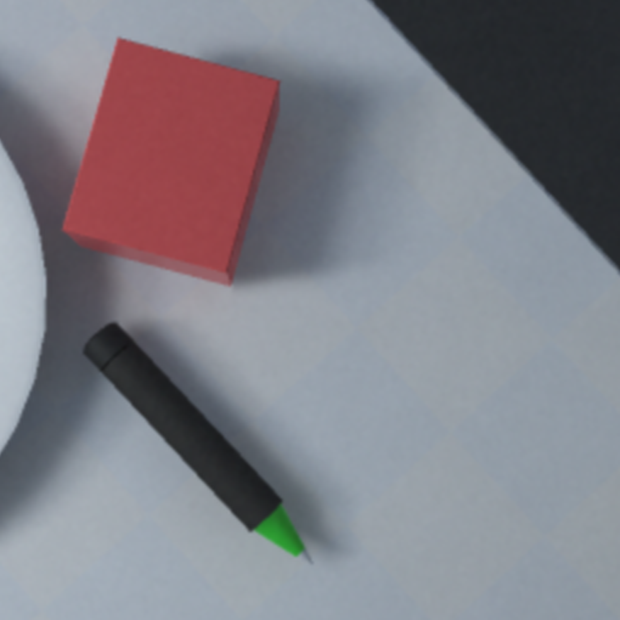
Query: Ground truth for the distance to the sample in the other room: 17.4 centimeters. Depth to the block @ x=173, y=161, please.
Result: About 29.6 centimeters.
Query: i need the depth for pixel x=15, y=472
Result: About 31 centimeters.
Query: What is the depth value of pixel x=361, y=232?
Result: About 32.7 centimeters.
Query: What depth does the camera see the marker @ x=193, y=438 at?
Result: About 29.9 centimeters.
